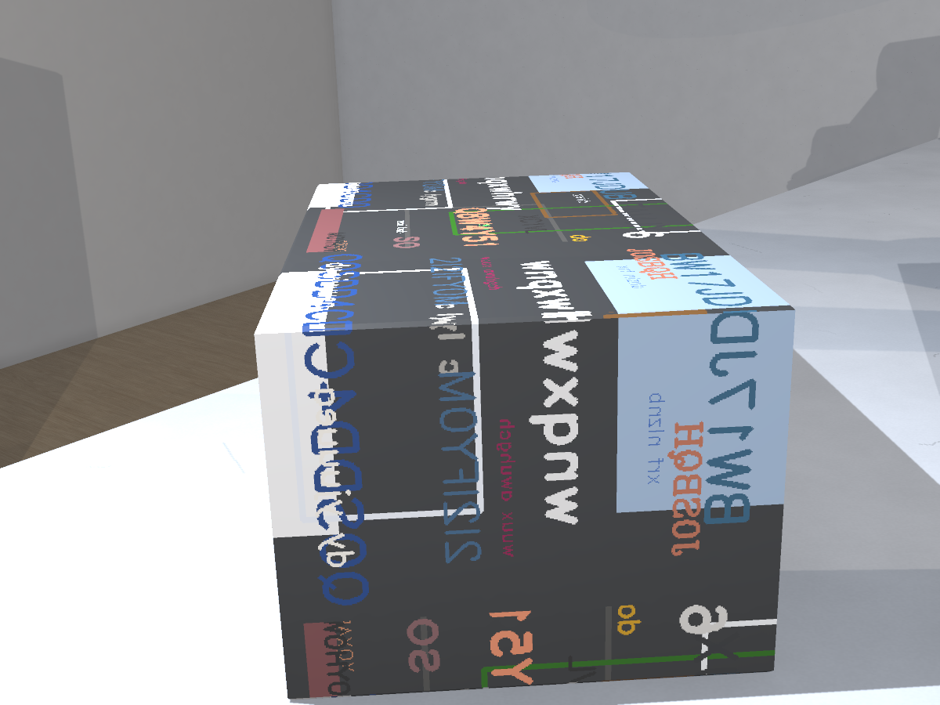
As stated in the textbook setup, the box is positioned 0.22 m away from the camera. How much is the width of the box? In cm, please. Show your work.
Distance = 22.0 cm (from the question)
Opposite edges: (264, 444), (788, 413)
Size in the image = sqrt((788 - 264)^2 + (444 - 413)^2) = 525 px
Focal length ≈ 1140 px
Actual size = distance * size in the image / focal length = 22.0 * 525 / 1140 = 10.1 cm
